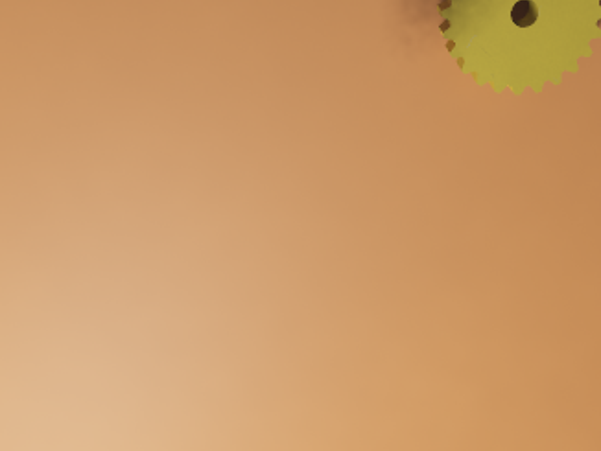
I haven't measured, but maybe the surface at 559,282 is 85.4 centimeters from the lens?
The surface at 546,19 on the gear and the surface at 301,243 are 9.2 centimeters apart.
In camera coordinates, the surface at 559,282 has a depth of 20.8 centimeters.
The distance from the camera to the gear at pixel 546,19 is 16.6 centimeters.
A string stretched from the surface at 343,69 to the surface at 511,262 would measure 7.7 centimeters.
